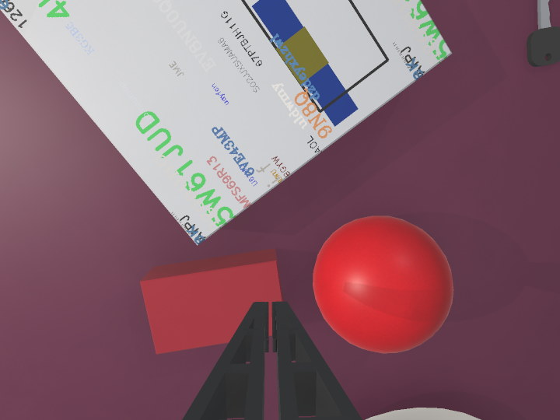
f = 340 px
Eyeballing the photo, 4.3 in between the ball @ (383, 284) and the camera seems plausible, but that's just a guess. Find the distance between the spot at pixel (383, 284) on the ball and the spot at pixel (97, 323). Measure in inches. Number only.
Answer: 6.6
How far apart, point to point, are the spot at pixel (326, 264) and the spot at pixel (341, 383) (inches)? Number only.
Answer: 4.2
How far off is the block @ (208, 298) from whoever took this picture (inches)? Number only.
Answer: 6.9
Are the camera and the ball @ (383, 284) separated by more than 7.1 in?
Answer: no
